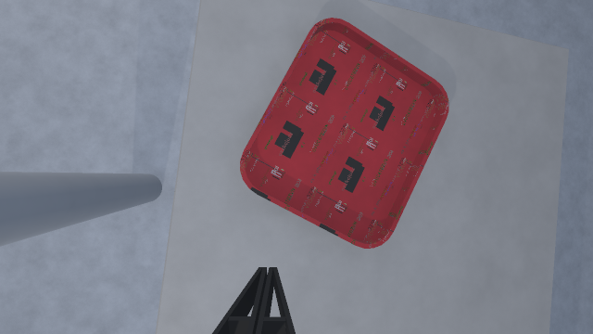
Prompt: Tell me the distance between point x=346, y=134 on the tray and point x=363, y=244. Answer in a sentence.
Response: As the crow flies, point x=346, y=134 on the tray to point x=363, y=244 is 13.8 cm.

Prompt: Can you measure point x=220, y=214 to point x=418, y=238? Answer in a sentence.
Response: The direct distance between point x=220, y=214 and point x=418, y=238 works out to 26.3 cm.

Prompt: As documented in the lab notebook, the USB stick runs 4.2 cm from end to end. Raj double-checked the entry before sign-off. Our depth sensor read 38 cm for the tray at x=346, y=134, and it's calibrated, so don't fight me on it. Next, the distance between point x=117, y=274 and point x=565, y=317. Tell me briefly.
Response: From point x=117, y=274 to point x=565, y=317 it is 175 cm.

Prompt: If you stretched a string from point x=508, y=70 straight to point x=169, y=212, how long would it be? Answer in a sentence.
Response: A string stretched from point x=508, y=70 to point x=169, y=212 would measure 93.4 cm.

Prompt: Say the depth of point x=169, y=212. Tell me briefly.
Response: Measured from the camera, point x=169, y=212 is 94.3 cm away.

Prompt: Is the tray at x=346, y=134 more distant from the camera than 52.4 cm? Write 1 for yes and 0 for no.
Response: 0

